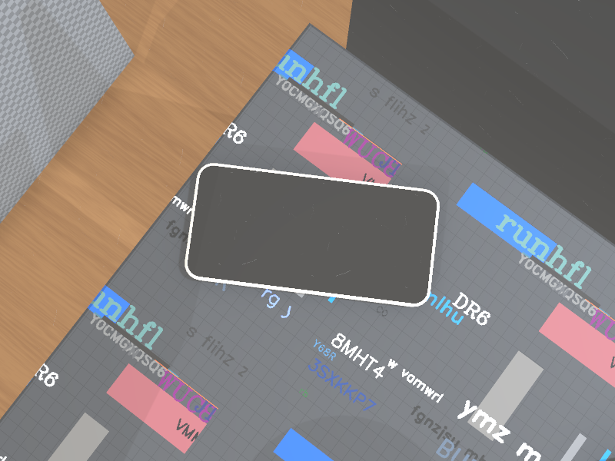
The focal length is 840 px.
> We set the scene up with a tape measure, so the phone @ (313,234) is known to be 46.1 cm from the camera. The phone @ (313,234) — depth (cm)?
46.1 cm
